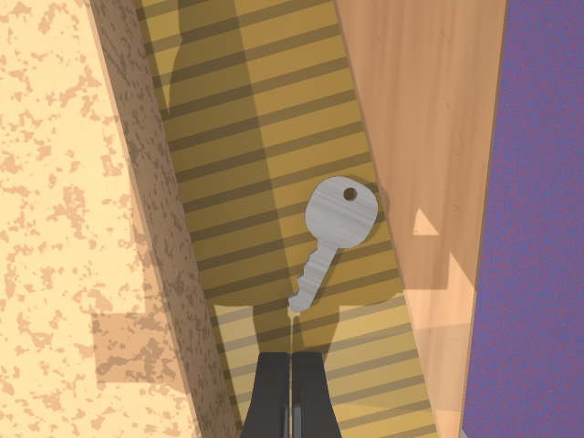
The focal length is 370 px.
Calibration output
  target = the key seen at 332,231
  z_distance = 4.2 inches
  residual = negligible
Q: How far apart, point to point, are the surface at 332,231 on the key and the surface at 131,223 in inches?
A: 2.1
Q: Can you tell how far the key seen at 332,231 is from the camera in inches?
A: 4.2
